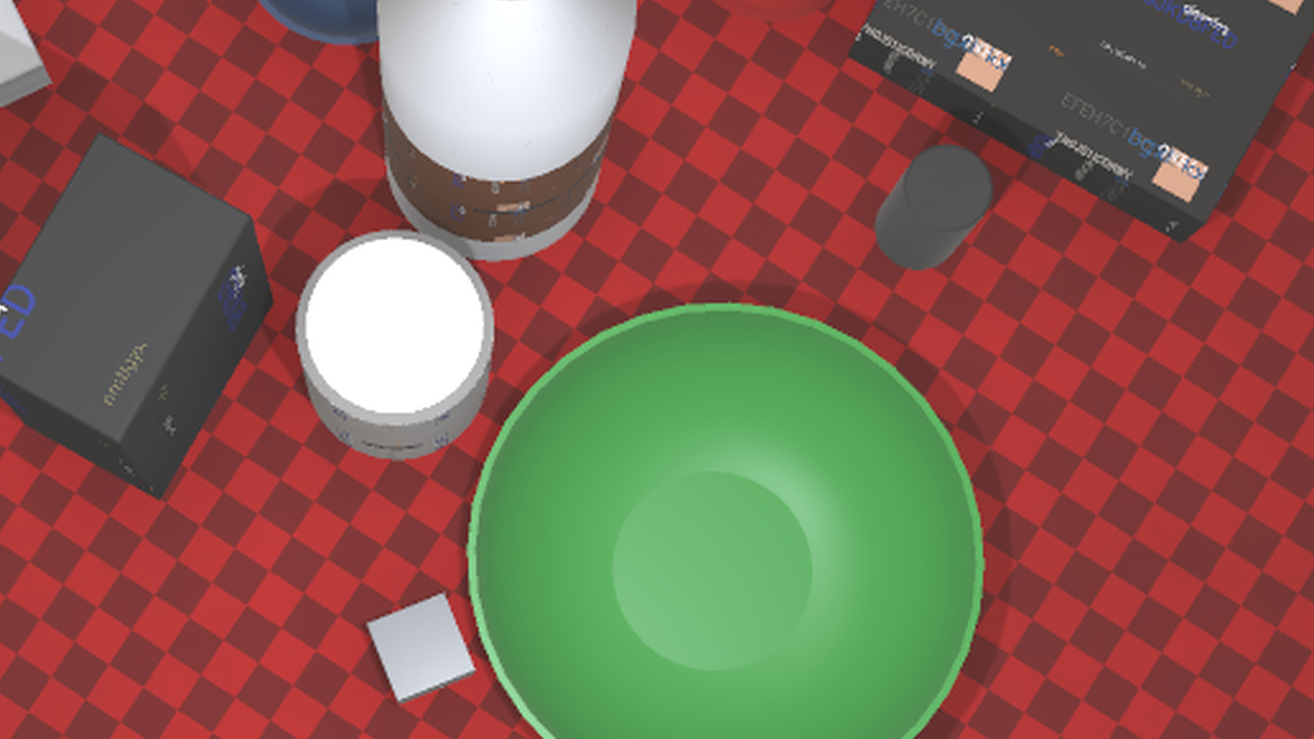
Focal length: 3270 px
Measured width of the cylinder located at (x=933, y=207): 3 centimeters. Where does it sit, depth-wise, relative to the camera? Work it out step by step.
True size = 3.0 cm, as given
Opposite edges: (900, 179), (966, 235)
Size in the image = sqrt((966 - 900)**2 + (235 - 179)**2) = 87 px
Depth = focal length * true size / size in the image = 3270 * 3.0 / 87 = 112.8 cm
